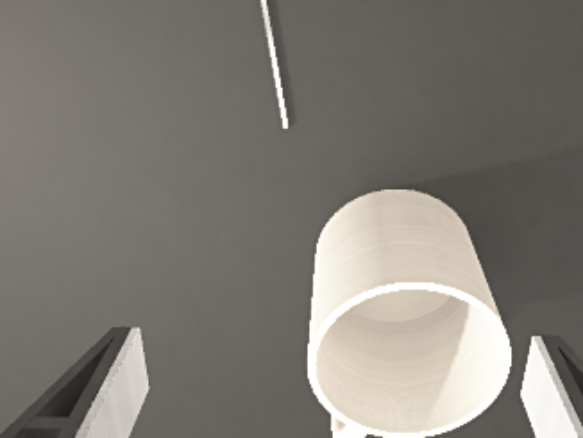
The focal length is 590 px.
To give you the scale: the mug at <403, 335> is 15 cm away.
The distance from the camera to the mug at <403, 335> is 15 cm.
